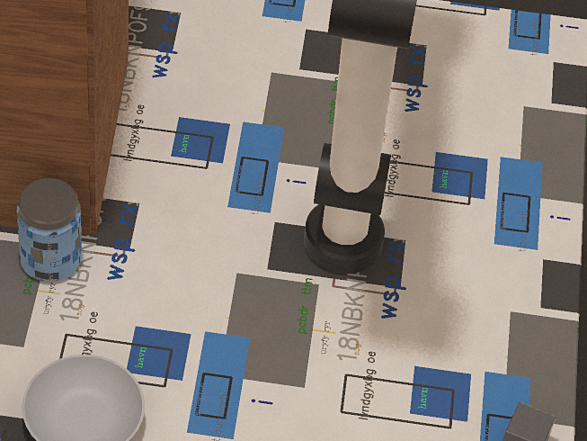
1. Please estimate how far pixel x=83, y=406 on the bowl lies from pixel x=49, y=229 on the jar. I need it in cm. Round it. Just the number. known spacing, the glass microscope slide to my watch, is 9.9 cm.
21
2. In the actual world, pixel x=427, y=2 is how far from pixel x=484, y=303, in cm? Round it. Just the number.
51
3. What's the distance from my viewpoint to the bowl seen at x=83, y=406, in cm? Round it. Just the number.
227
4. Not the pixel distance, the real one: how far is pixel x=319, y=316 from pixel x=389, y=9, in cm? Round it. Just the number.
56
